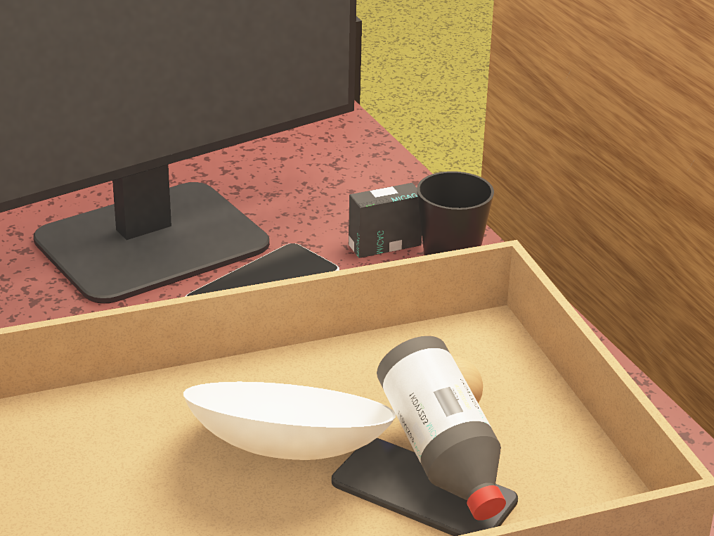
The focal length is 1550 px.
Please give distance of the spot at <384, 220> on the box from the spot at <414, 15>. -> approximately 2.7 m
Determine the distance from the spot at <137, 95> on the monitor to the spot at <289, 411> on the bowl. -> approximately 0.4 m
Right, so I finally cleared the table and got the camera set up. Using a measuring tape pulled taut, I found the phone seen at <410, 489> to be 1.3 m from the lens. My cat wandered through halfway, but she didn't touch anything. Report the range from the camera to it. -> 1.3 m
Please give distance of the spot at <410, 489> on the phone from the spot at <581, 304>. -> approximately 0.7 m
